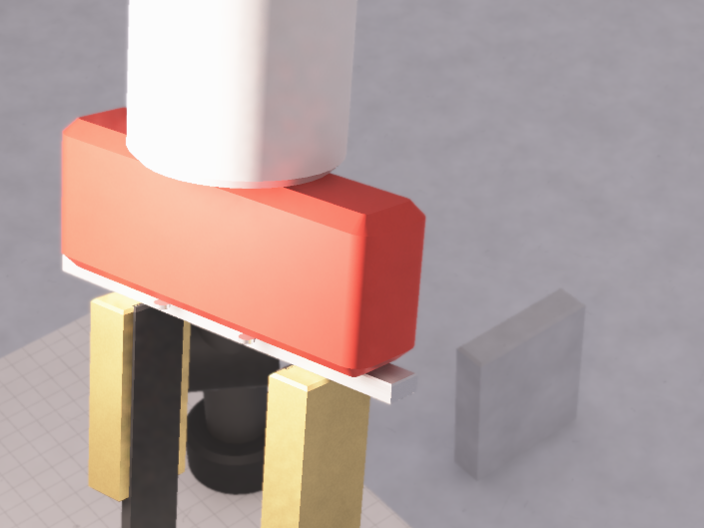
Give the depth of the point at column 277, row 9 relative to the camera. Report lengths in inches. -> 18.1 inches
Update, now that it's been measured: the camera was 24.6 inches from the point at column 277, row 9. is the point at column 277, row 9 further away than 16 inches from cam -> yes
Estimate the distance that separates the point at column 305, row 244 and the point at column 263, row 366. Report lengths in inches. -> 31.2 inches
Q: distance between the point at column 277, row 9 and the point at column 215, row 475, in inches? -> 36.2 inches
